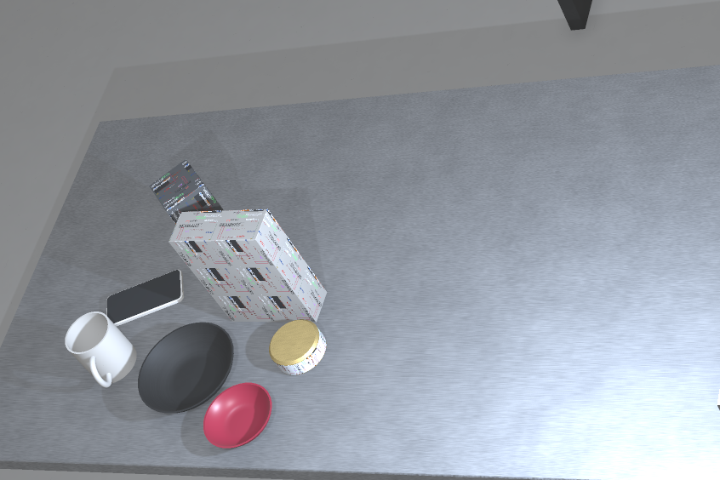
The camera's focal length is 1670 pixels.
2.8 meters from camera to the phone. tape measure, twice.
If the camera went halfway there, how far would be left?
1.4 meters
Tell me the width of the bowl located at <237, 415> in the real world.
0.1 meters
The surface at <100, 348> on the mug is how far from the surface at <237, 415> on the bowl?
0.3 meters
